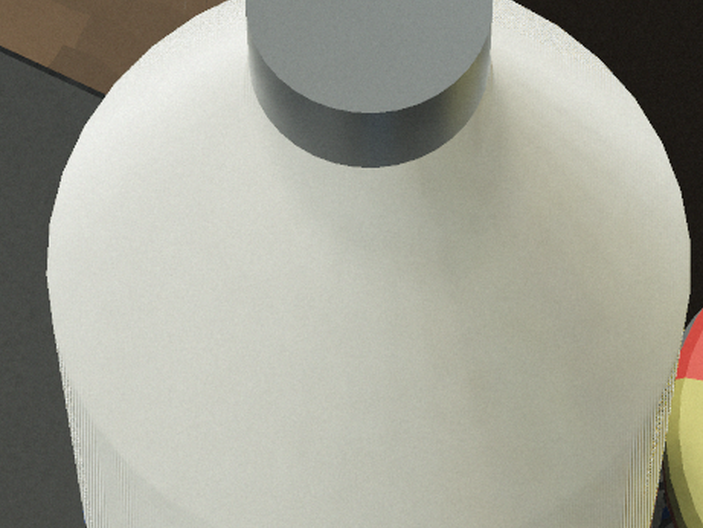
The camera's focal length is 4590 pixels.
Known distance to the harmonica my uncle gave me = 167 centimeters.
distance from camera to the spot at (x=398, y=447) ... 60 centimeters
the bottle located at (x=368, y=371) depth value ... 59 centimeters
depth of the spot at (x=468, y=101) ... 56 centimeters
